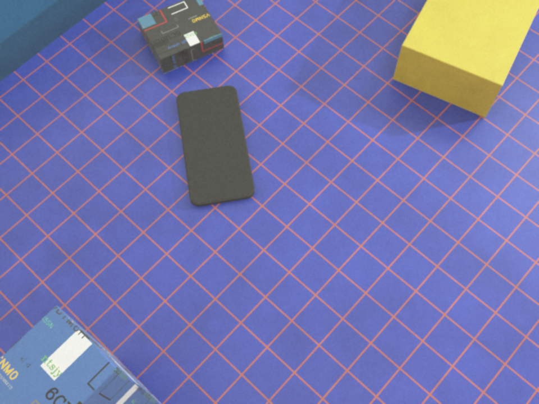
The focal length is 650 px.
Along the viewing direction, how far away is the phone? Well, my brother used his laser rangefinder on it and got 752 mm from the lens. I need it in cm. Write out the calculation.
Distance ≈ 75.2 cm (your figure)
There's nothing to calculate: the depth is 75.2 cm.
